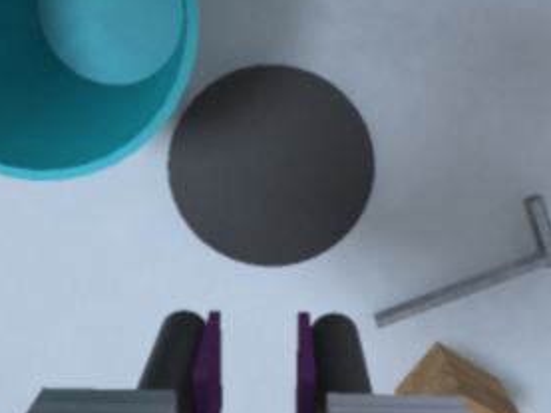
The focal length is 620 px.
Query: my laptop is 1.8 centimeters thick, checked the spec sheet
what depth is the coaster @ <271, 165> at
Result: about 26.6 centimeters
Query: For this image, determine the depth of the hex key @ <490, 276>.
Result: about 28 centimeters
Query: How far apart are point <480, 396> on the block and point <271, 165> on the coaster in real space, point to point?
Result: about 13.5 centimeters
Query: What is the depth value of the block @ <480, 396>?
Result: about 26.5 centimeters
